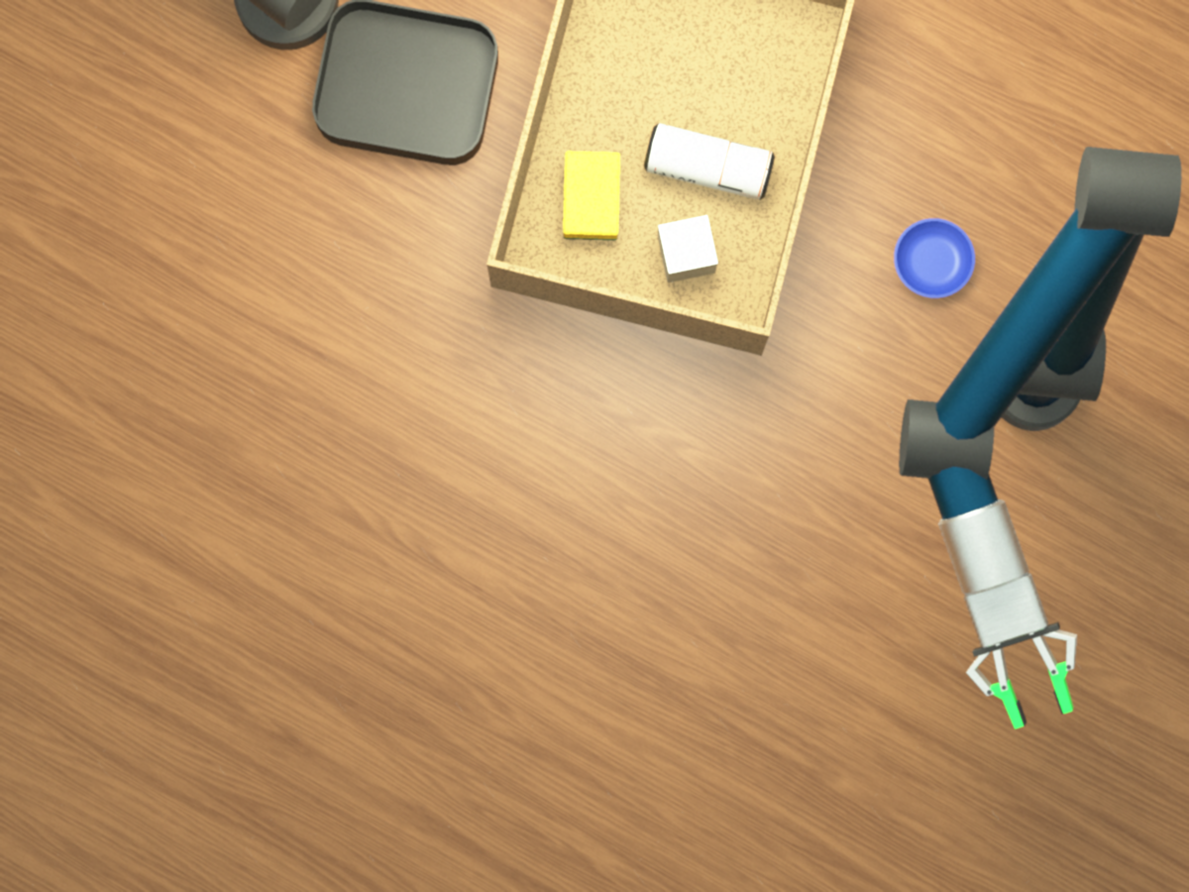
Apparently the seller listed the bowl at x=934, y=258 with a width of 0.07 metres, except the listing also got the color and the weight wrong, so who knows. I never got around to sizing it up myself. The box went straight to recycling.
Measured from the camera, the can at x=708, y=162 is 2.86 metres away.
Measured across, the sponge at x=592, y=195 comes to 0.06 metres.
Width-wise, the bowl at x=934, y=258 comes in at 0.09 metres.
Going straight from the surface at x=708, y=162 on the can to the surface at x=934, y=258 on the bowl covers 0.27 metres.
